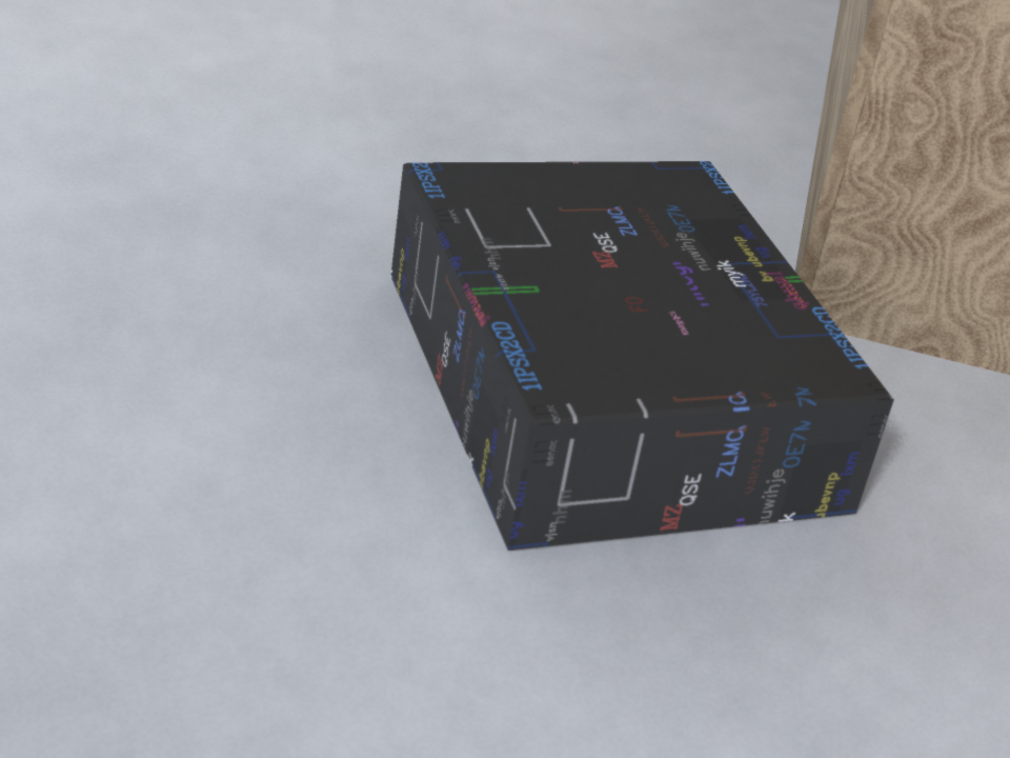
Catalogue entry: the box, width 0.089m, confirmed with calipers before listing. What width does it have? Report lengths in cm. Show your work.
Actual span ≈ 8.9 cm (from the question)
No estimate is needed, so the answer is 8.9 cm.
